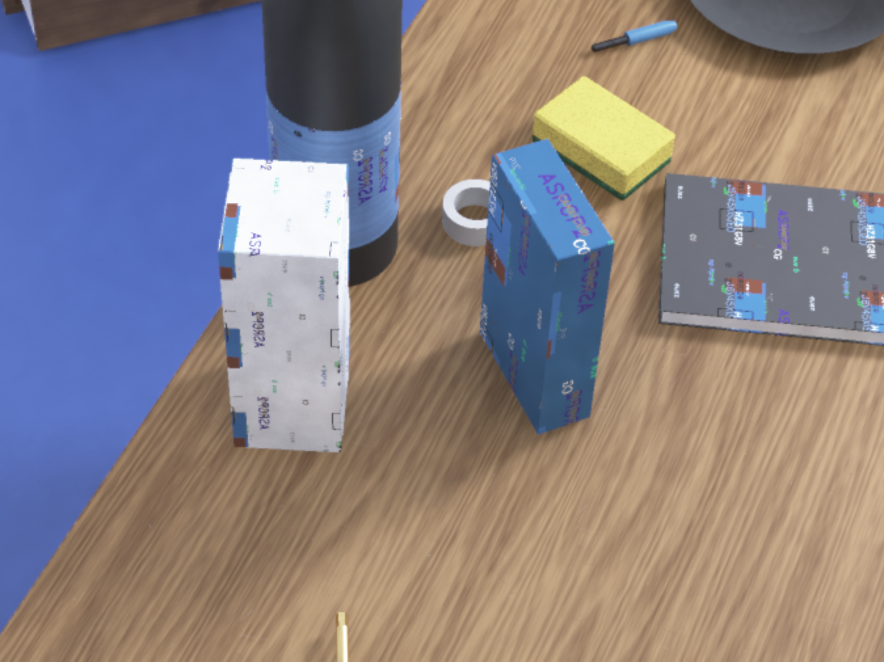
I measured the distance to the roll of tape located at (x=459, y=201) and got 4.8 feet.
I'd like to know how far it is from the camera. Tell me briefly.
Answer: In camera coordinates, the roll of tape located at (x=459, y=201) has a depth of 4.8 feet.
